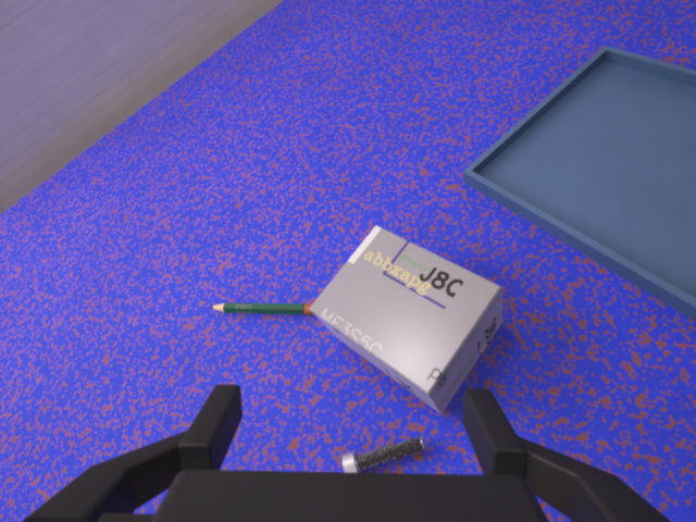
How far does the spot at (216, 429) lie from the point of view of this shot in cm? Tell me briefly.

11.1 centimetres.

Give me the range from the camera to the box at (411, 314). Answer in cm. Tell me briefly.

Around 21 centimetres.

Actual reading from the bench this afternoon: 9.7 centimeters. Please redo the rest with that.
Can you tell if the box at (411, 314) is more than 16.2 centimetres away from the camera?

Nope

